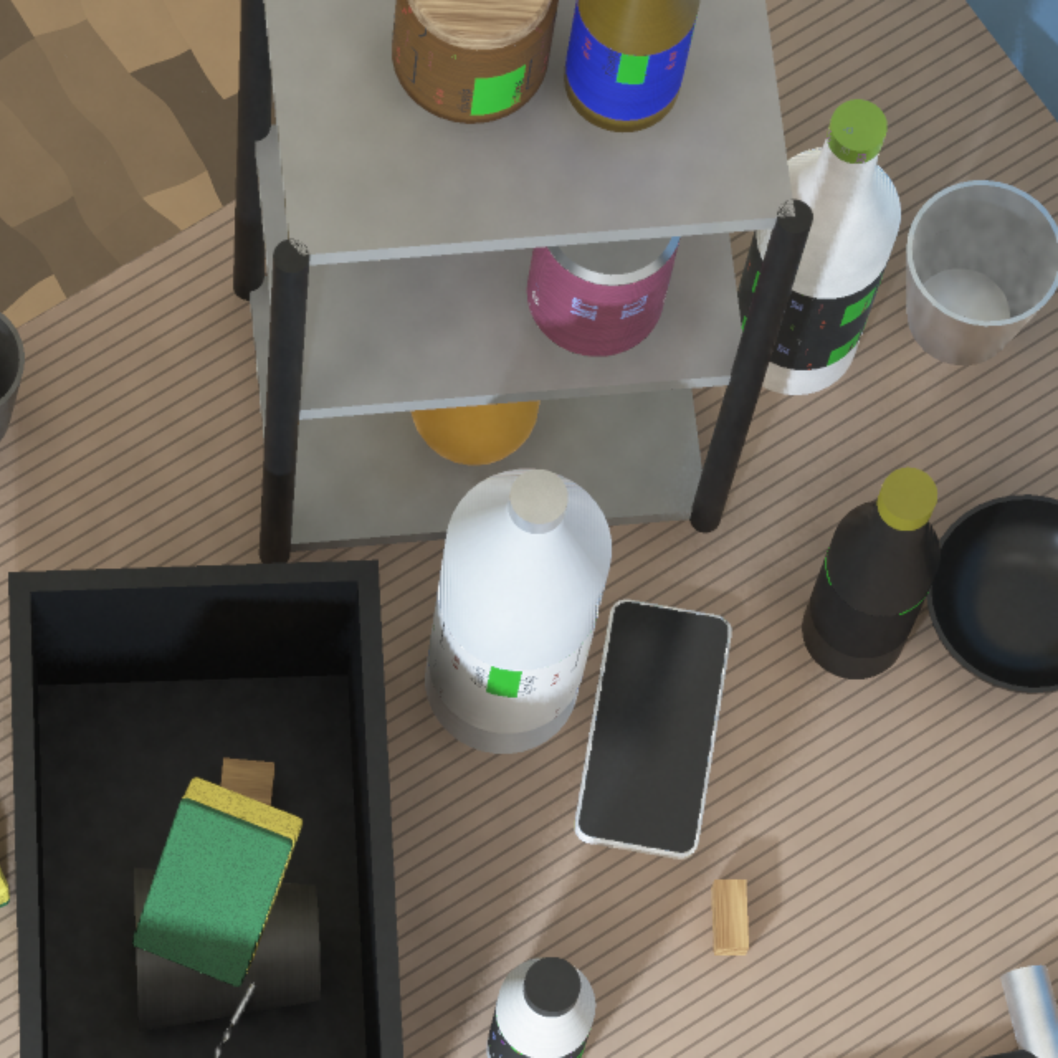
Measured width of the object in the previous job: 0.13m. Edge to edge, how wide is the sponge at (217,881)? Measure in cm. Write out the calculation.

Distance from the camera ≈ 265.7 cm
Opposite edges: (160, 861), (273, 902)
Apparent size = √((273 − 160)² + (902 − 861)²) = 120 px
Focal length ≈ 4990 px
Real size = distance from the camera × apparent size / focal length = 265.7 × 120 / 4990 = 6.4 cm
